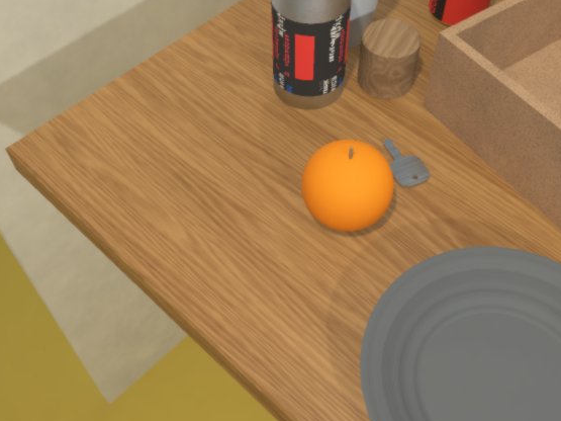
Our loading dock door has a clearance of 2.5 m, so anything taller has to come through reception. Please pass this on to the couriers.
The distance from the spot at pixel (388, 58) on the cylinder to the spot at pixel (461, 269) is 0.178 m.
